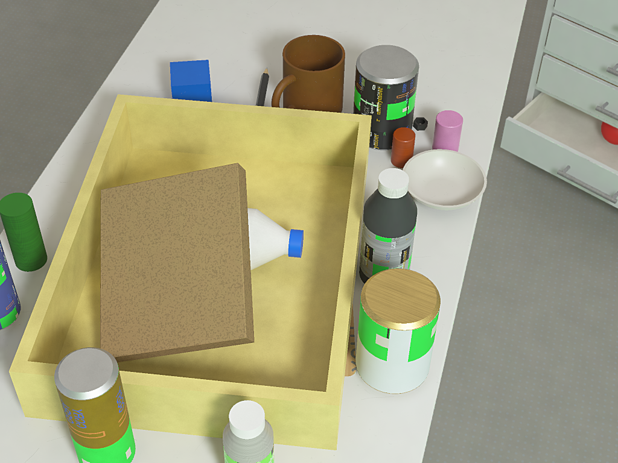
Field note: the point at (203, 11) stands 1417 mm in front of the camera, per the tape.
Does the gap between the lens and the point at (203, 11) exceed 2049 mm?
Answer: No
